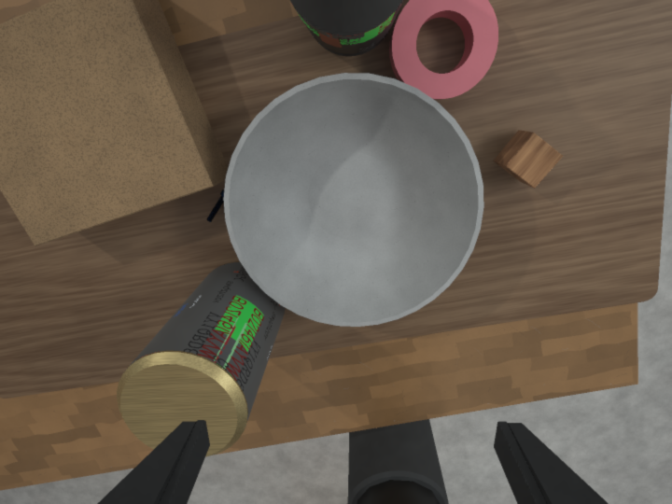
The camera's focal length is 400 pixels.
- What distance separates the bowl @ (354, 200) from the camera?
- 27.4 cm
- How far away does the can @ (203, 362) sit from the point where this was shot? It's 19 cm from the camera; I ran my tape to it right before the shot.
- 19 cm
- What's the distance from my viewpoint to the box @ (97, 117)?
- 23.2 cm
